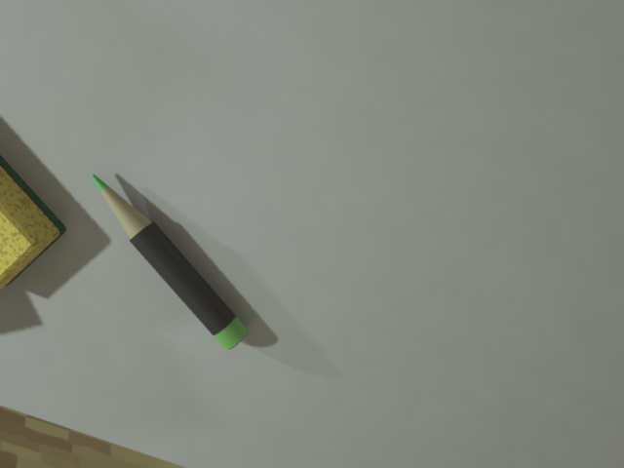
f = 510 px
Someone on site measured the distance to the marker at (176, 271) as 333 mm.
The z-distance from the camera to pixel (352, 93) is 295 mm.
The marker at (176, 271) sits 333 mm from the camera.
